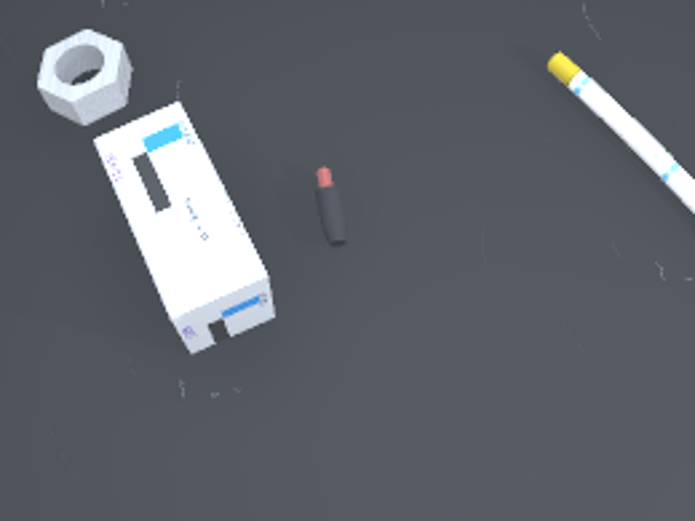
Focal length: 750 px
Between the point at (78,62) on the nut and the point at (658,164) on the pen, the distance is 27.6 cm.
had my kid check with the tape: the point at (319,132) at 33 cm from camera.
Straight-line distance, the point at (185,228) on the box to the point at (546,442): 16 cm.
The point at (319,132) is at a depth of 33 cm.
